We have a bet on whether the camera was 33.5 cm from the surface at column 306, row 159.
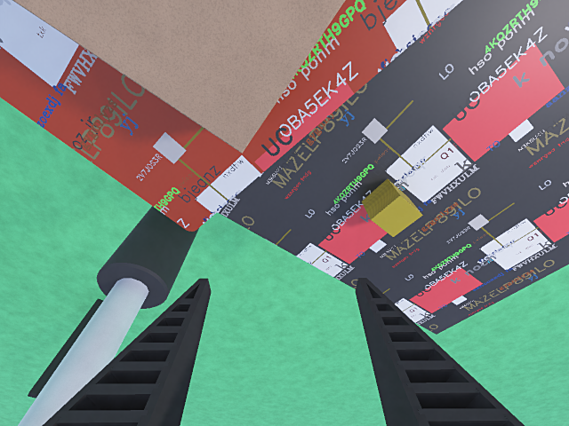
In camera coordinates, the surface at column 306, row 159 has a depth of 25.6 cm.
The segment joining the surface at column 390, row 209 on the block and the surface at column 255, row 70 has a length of 17.8 cm.
